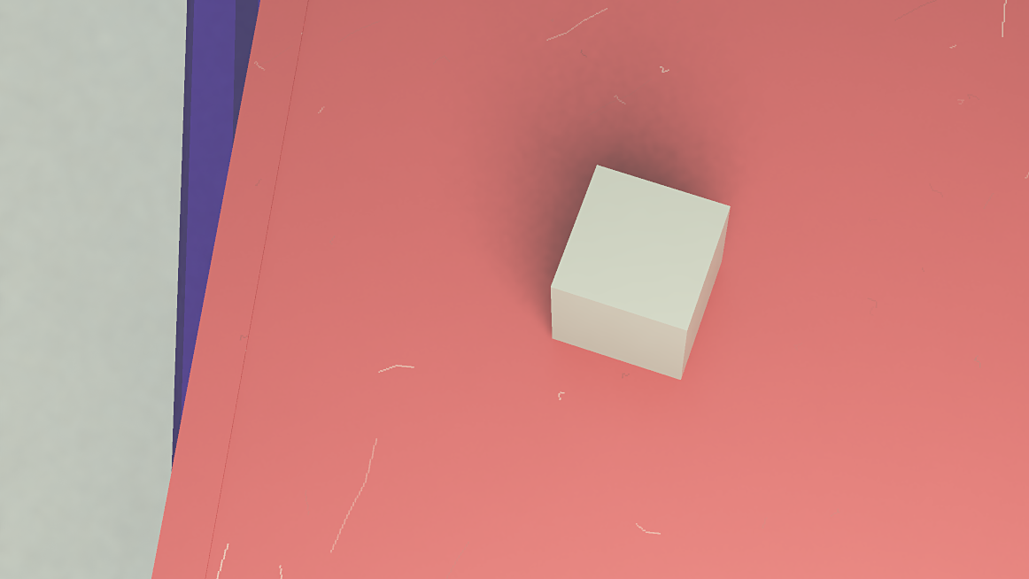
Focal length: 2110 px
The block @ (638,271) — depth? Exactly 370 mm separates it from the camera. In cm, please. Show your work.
Distance ≈ 37.0 cm (as stated)
So the depth is 37.0 cm.
